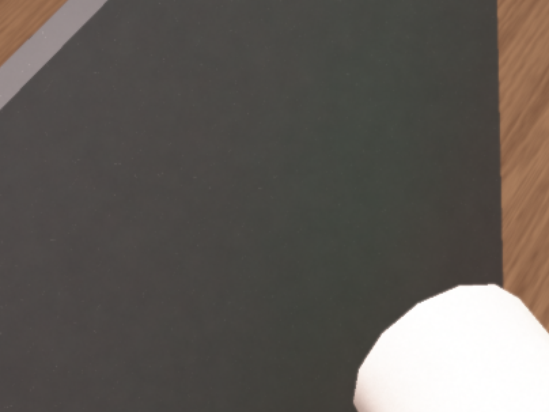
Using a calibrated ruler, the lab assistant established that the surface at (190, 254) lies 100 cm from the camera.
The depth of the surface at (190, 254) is 100 cm.
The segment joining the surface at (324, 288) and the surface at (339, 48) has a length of 19.5 cm.
